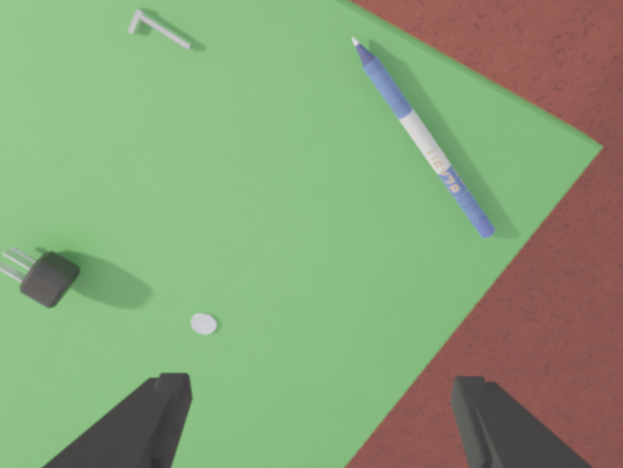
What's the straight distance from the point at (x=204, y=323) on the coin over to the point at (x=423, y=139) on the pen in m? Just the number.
0.203
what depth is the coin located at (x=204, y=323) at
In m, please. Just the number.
0.378
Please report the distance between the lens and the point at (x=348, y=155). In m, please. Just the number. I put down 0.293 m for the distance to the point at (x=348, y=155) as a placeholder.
0.314
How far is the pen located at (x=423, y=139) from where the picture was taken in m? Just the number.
0.297
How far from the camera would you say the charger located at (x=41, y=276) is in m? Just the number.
0.337
